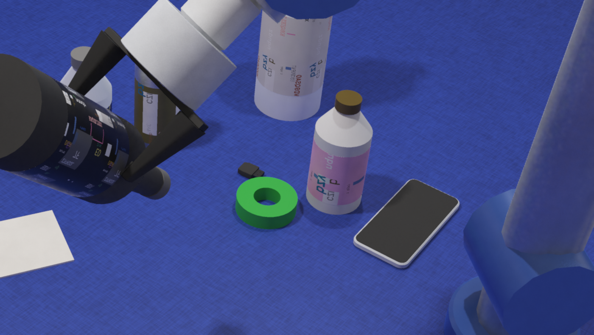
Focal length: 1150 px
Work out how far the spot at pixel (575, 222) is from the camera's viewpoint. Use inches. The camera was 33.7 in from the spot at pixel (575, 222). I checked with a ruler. 33.7 in
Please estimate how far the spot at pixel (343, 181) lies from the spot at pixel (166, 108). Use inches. 7.3 in
